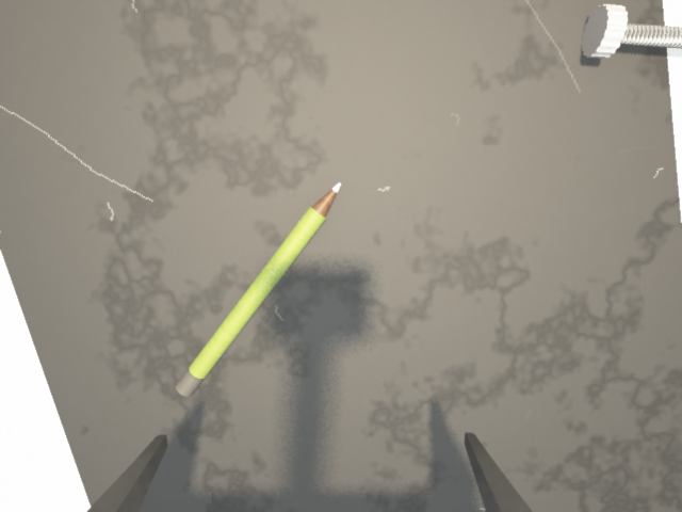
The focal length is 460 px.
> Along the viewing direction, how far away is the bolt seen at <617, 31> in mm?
Roughly 176 millimeters.
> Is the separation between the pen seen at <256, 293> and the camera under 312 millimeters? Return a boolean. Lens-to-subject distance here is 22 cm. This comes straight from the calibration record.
true
